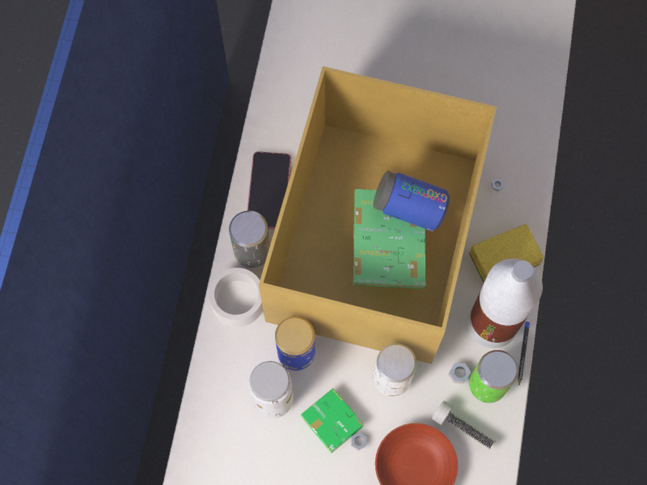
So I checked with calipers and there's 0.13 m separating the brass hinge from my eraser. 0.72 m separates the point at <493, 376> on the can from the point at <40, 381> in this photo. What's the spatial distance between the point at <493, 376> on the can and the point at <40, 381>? 0.72 m
